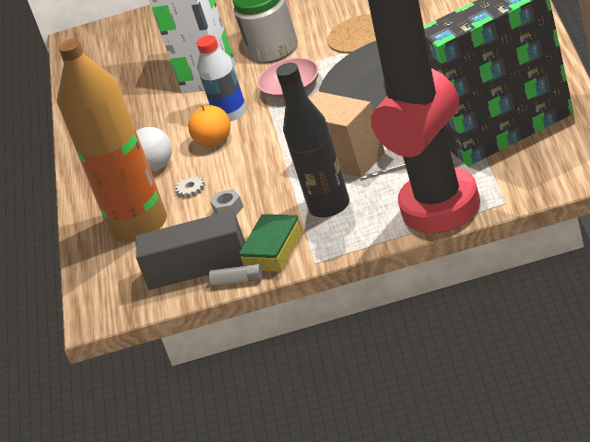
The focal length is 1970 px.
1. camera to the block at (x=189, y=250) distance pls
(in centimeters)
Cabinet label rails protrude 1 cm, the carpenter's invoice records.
267
